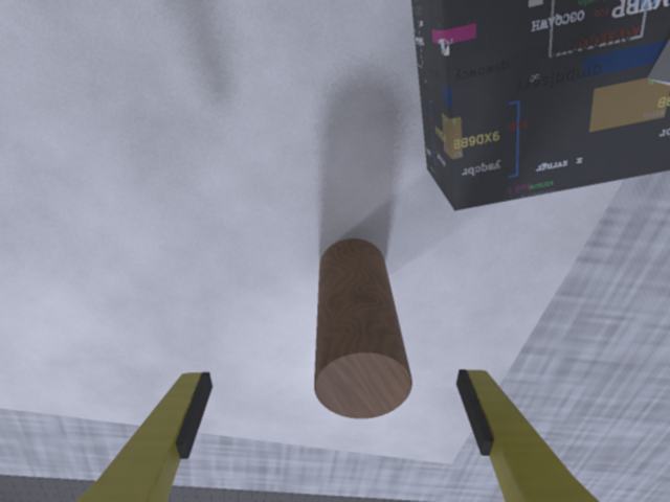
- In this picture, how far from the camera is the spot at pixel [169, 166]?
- It's roughly 0.158m from the lens.
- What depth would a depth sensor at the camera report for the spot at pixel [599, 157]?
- That's 0.114m.
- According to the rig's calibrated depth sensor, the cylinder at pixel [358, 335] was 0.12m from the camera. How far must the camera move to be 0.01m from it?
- That comes to 0.11m.
